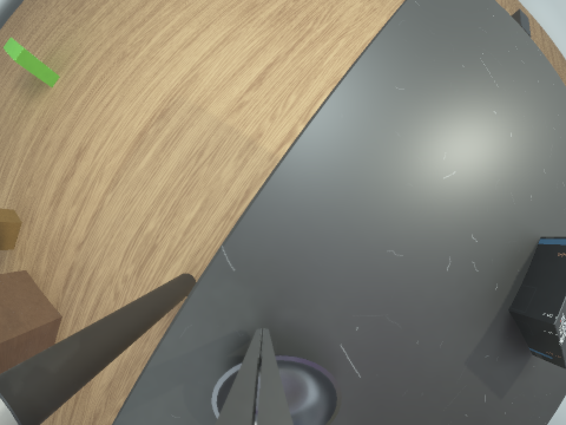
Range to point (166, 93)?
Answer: 1.055 m.
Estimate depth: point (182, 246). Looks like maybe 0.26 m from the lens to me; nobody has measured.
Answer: 1.023 m.
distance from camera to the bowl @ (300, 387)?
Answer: 0.136 m.
